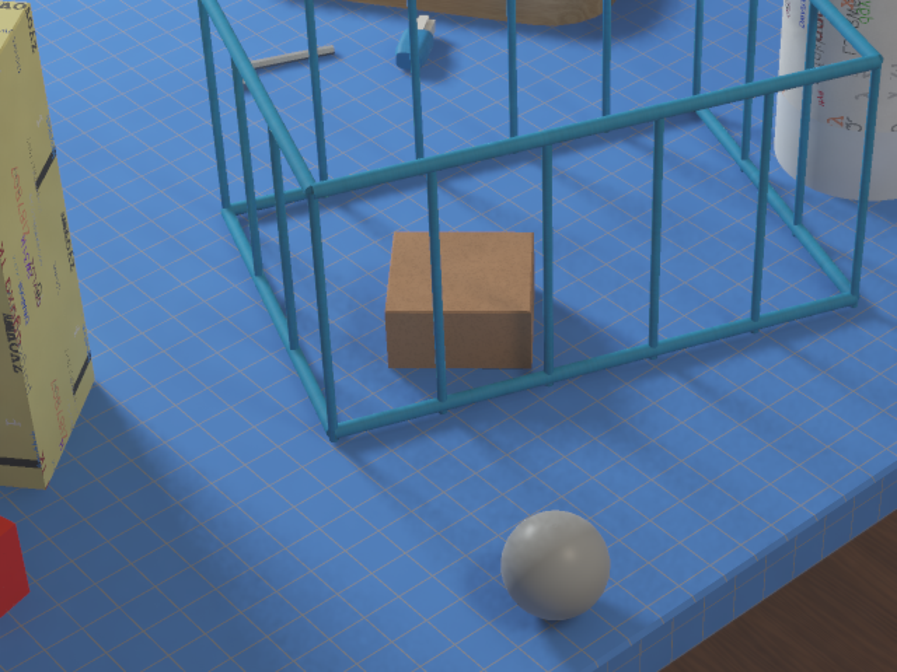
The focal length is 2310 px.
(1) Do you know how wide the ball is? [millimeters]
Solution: 42 millimetres
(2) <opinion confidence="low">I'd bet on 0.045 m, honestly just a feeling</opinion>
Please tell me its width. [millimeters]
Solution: 42 millimetres
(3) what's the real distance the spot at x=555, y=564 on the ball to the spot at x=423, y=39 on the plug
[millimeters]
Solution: 425 millimetres
